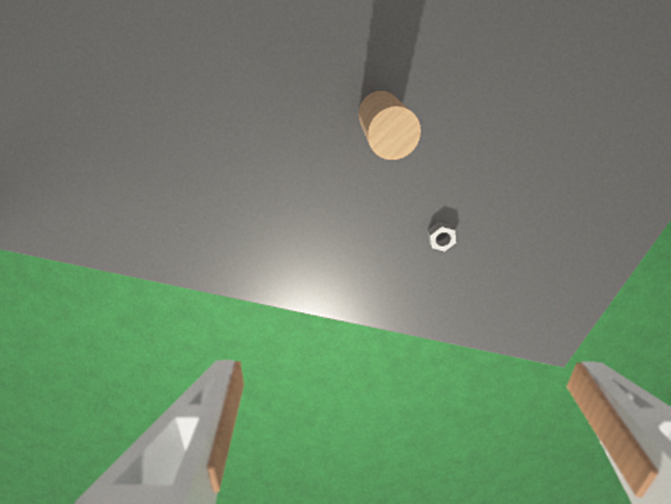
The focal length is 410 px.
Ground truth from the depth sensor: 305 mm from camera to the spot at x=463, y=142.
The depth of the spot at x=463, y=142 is 305 mm.
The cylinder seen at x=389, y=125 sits 233 mm from the camera.
